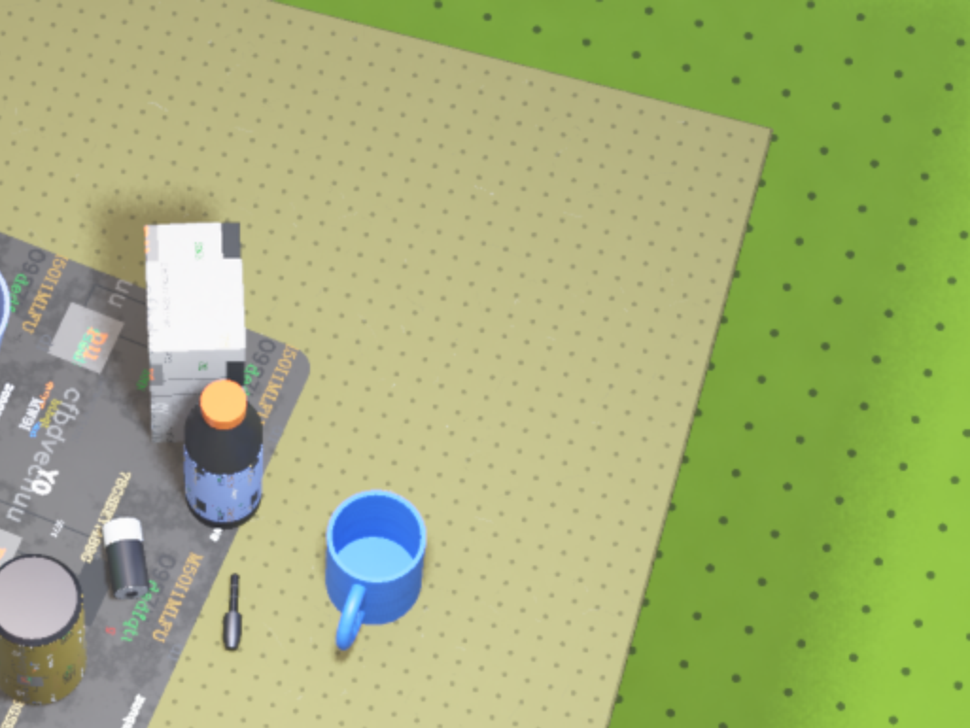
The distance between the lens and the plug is 3.9 m.
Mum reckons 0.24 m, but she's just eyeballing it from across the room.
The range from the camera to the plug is 3.9 m.
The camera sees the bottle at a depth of 3.83 m.
